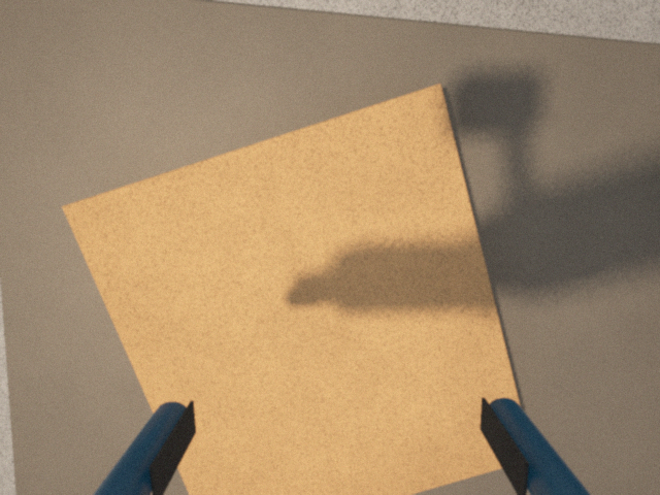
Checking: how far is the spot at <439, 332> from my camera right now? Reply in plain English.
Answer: Its depth is about 26.2 cm.
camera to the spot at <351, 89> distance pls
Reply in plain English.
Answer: 26.7 cm or so.
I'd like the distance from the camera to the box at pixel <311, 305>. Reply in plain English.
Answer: Approximately 25.6 cm.
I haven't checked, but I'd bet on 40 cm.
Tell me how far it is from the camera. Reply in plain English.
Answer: 25.6 cm, roughly.
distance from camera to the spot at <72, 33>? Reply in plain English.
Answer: 25.8 cm or so.
